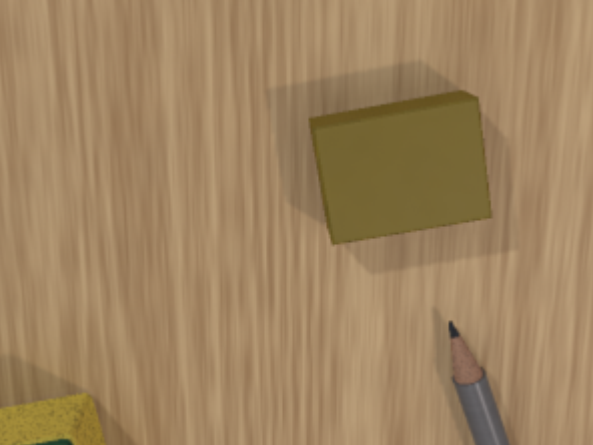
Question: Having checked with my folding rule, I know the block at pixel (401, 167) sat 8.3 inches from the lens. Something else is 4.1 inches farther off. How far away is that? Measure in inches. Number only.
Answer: 12.4

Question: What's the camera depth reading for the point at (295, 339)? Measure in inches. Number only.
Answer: 9.7

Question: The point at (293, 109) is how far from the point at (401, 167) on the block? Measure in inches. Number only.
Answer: 1.5

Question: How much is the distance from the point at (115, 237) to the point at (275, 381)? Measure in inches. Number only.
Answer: 2.9

